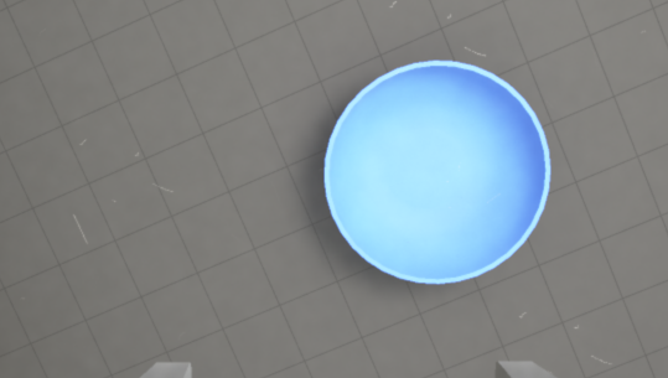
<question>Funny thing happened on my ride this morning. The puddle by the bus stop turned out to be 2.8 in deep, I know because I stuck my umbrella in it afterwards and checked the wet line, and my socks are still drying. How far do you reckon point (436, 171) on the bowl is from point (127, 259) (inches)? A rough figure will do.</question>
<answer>10</answer>
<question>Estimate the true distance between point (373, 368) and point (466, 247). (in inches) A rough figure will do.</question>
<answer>5</answer>
